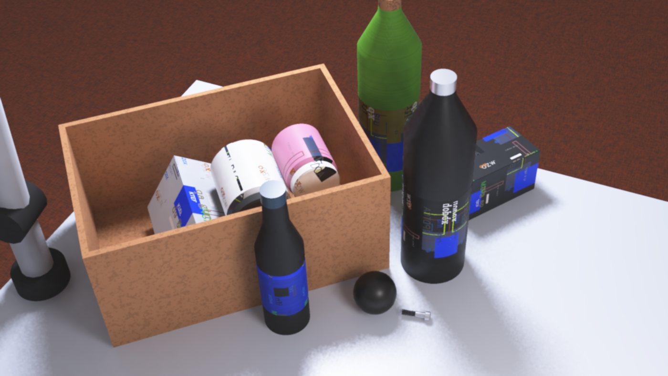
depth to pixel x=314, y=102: 1290 mm.
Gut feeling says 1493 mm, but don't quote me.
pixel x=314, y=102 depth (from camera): 1290 mm.
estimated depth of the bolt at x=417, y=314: 1124 mm.
